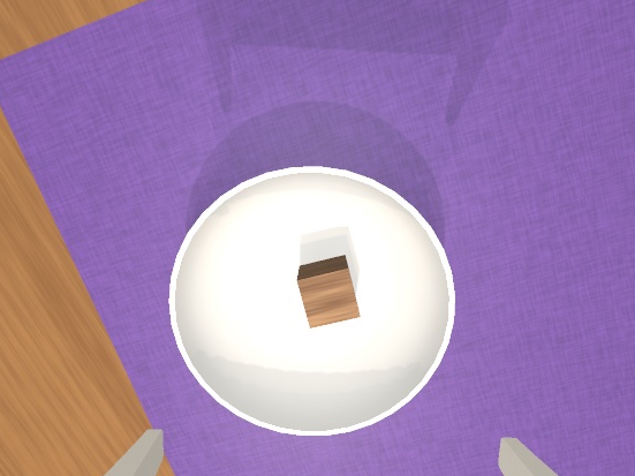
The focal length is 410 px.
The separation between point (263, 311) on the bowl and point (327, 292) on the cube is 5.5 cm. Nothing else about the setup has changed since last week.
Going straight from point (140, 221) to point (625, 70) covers 29.5 cm.
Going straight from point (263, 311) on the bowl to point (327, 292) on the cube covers 5.5 cm.
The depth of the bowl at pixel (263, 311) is 26 cm.
